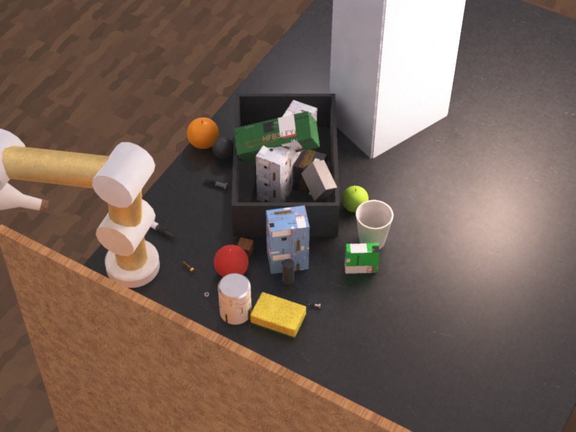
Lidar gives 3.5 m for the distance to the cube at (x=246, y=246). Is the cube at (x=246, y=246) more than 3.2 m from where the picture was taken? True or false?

True

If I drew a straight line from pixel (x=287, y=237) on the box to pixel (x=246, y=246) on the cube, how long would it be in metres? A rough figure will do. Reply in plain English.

0.2 m

